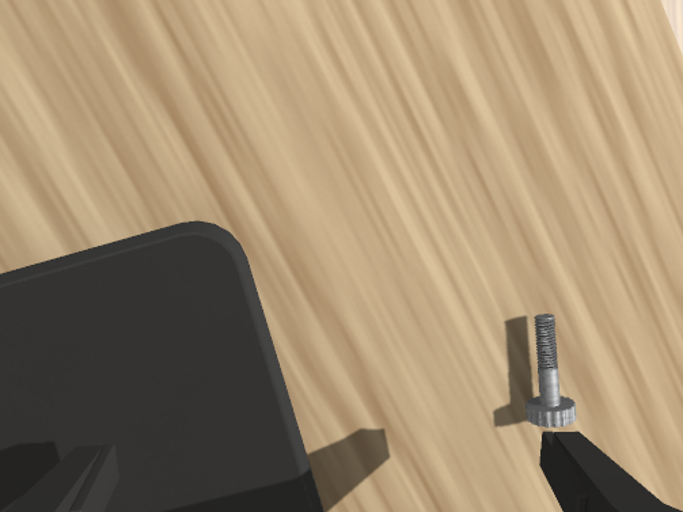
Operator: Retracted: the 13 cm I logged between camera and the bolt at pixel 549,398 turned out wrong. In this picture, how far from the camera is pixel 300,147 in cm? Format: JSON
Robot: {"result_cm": 13.1}
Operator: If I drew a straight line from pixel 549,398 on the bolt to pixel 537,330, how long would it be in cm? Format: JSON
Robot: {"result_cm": 1.4}
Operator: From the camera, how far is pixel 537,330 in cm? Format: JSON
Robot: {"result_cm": 13.6}
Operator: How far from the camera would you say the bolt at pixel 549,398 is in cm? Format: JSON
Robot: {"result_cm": 13.6}
